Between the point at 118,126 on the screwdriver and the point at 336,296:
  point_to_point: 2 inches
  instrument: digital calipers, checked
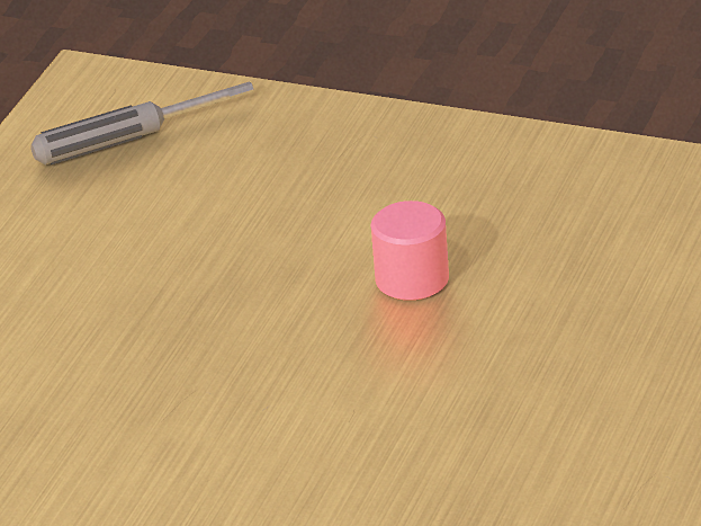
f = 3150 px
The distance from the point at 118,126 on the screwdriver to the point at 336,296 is 2 inches.
